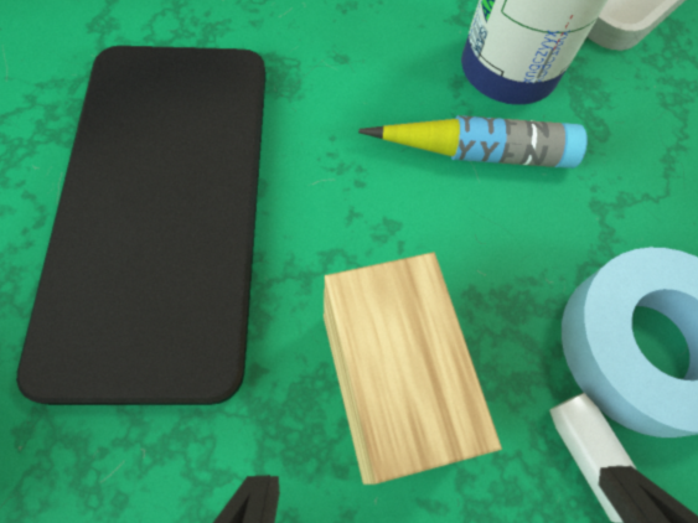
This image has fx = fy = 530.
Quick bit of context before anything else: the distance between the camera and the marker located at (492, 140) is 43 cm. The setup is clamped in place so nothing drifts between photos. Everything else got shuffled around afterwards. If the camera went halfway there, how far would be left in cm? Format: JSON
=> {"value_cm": 21.5}
